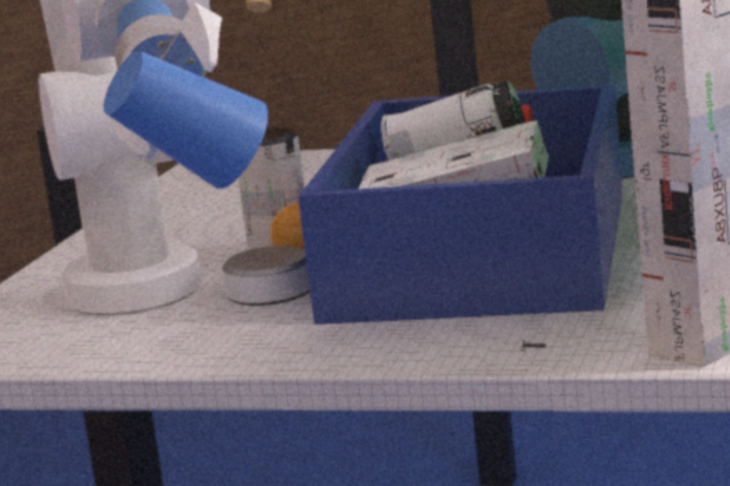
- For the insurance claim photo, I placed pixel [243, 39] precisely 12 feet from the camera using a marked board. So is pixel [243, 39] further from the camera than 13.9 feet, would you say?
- No.
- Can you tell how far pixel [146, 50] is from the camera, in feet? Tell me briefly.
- 3.6 feet from the camera.
